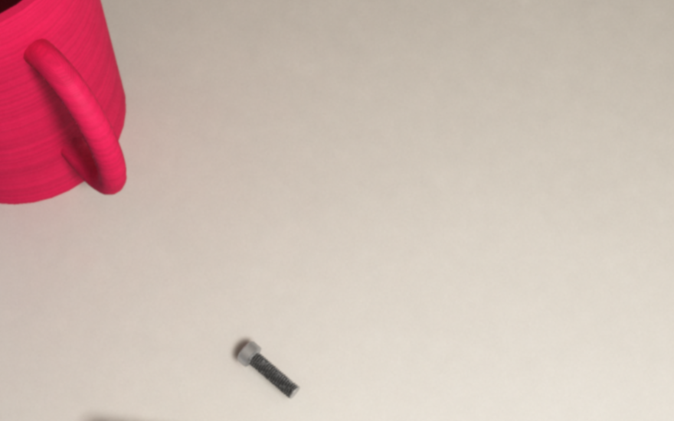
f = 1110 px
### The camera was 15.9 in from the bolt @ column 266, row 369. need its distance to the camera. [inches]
15.9 in

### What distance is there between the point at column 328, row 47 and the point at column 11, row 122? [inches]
5.8 in

